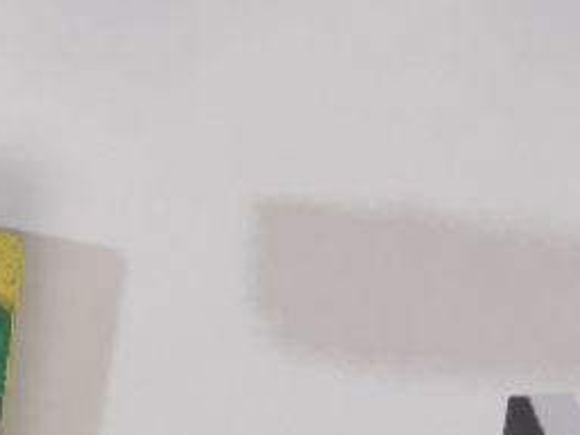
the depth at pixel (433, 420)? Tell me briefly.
The z-distance from the camera to pixel (433, 420) is 24.1 cm.
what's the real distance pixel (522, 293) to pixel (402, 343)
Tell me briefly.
Straight-line distance, pixel (522, 293) to pixel (402, 343): 2.3 cm.
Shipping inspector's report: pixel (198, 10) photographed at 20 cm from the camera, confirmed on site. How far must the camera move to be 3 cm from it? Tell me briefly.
Going by the figure you gave, it's 17 cm.
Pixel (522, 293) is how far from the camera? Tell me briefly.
The range from the camera to pixel (522, 293) is 23.4 cm.
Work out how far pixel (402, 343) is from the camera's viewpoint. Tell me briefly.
Measured from the camera, pixel (402, 343) is 23.7 cm away.
